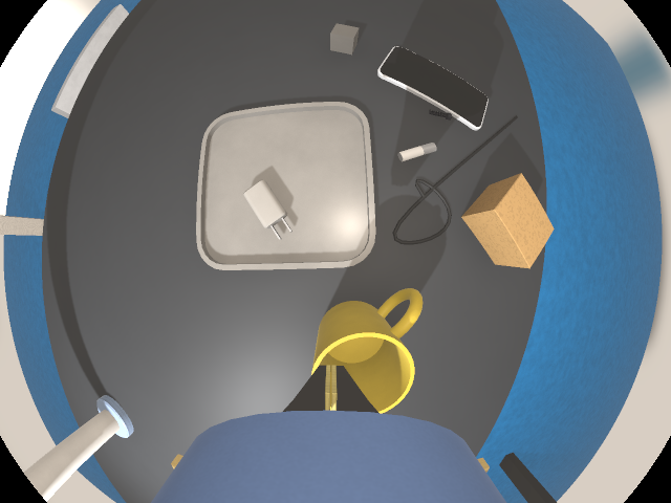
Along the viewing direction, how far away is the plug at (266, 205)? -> 21.2 cm
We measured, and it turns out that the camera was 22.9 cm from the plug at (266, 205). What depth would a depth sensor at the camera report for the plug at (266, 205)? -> 22.9 cm
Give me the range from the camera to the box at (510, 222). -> 18.8 cm
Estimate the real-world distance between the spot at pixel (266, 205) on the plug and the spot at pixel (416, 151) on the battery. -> 17.4 cm
